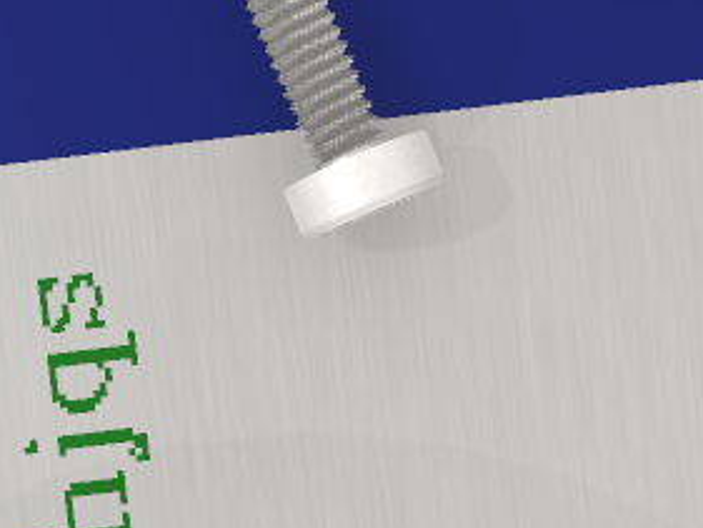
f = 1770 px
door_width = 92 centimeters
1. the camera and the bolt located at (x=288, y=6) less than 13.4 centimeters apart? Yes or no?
No
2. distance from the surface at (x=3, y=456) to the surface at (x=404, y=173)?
Approximately 5.1 centimeters.
